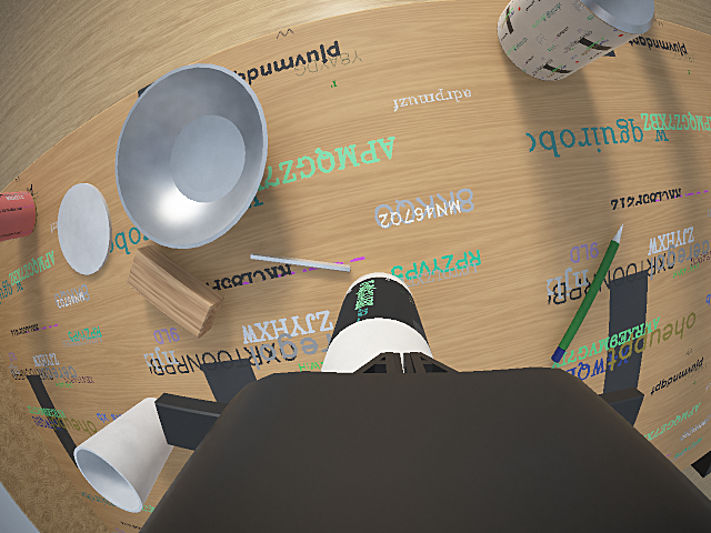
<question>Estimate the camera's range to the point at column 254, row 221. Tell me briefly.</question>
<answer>9.7 inches.</answer>
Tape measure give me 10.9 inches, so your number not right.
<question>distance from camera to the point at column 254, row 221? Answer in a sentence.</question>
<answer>I'll go with the given 10.9 inches.</answer>
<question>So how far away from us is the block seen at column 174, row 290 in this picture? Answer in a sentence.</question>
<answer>The camera is 10.5 inches from the block seen at column 174, row 290.</answer>
